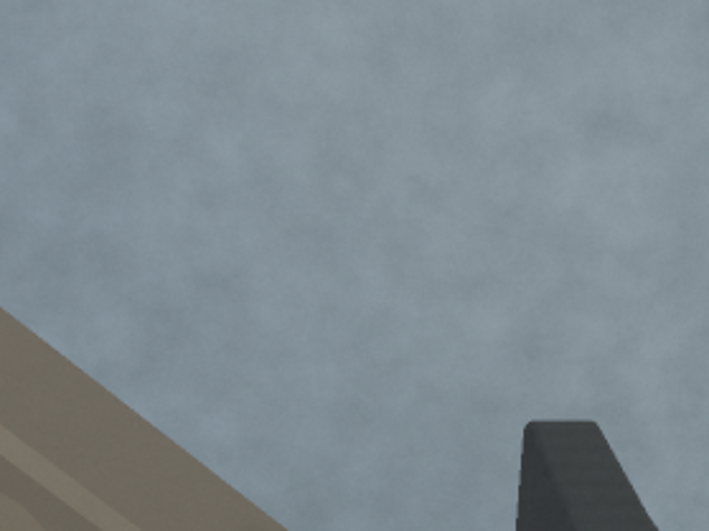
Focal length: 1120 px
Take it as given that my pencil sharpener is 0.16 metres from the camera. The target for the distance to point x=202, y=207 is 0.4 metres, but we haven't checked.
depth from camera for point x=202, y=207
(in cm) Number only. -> 100.6
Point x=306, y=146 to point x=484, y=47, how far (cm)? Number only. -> 17.8
